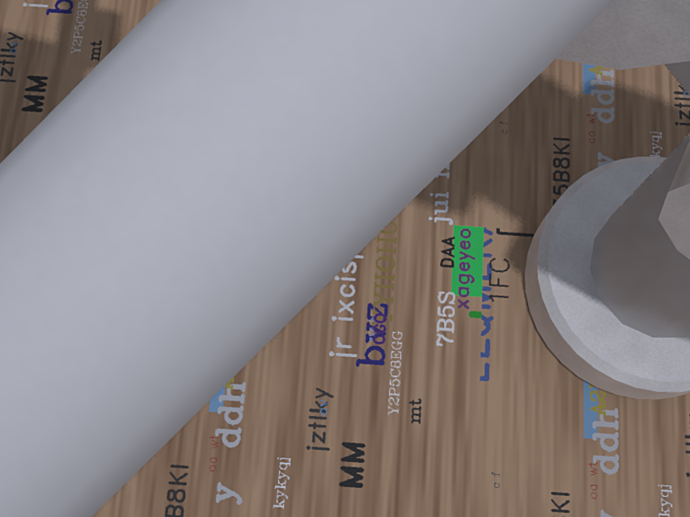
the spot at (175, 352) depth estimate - 17 cm
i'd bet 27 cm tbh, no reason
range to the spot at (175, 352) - 17 cm
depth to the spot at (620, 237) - 36 cm
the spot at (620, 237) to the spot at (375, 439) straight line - 14 cm
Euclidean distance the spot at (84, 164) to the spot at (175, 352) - 4 cm
